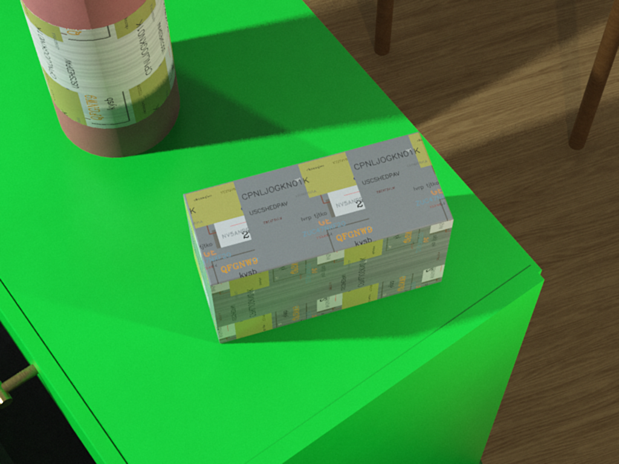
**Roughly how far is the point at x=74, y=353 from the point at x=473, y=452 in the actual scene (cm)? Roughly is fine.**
46 cm

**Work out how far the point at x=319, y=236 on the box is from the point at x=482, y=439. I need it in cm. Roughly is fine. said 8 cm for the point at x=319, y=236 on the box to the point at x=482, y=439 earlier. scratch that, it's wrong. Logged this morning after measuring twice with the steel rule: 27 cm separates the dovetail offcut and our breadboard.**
44 cm

